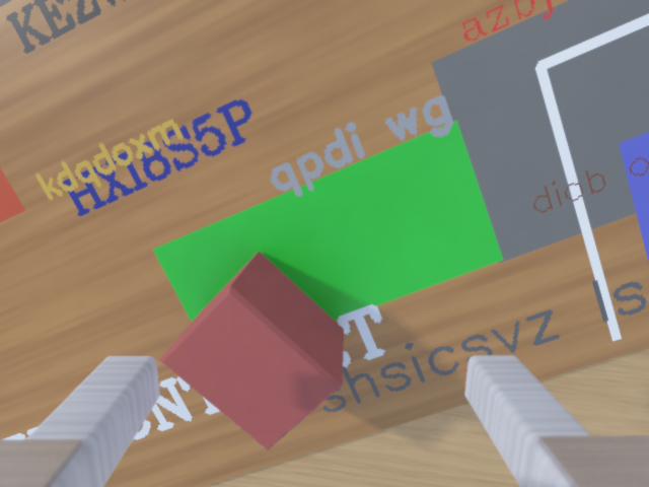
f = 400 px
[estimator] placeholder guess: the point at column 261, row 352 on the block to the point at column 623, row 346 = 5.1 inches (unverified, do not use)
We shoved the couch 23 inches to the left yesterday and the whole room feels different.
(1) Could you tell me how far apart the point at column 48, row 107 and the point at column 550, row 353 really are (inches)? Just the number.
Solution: 8.8
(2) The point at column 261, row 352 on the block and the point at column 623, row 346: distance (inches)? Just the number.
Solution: 5.8
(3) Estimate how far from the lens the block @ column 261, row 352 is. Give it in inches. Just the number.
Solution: 5
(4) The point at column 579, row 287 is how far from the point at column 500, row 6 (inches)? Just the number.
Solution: 4.3
